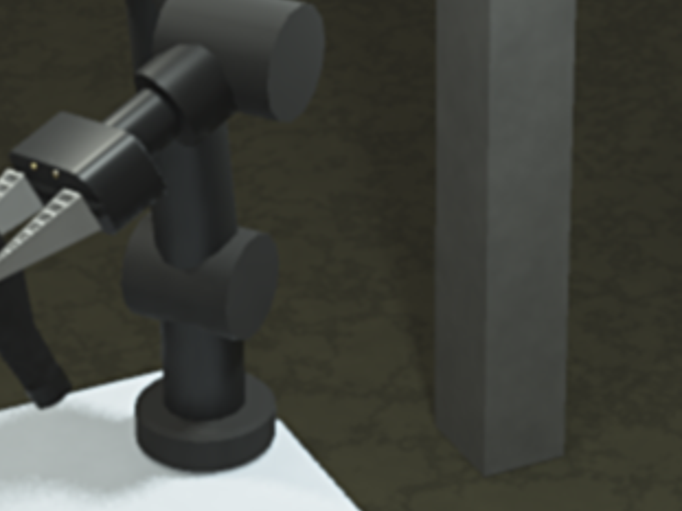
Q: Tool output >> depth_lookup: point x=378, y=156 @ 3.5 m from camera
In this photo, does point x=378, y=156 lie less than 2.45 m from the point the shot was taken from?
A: No
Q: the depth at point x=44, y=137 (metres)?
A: The camera is 1.83 m from point x=44, y=137.
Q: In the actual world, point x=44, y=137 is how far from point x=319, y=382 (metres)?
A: It comes to 1.32 m.
